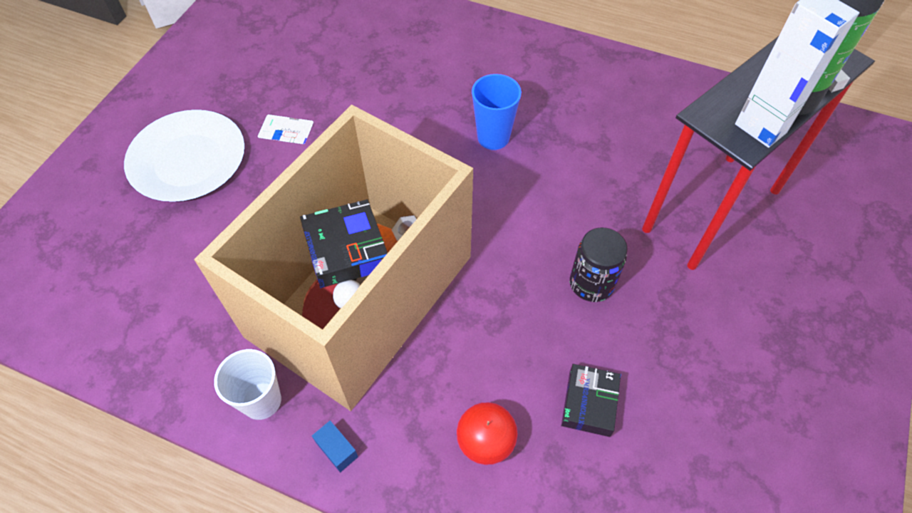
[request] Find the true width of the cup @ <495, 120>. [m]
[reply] roughly 0.069 metres
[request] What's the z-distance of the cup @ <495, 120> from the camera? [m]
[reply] roughly 1.109 metres
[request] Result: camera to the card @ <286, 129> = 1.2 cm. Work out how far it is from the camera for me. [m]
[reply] I think there's been a mix-up: it looks like 1.211 metres, not 1.2 cm.
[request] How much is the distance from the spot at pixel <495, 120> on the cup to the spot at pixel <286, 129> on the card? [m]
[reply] roughly 0.378 metres
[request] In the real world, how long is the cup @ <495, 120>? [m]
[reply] roughly 0.12 metres
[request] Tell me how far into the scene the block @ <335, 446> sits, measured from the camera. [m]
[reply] roughly 0.887 metres
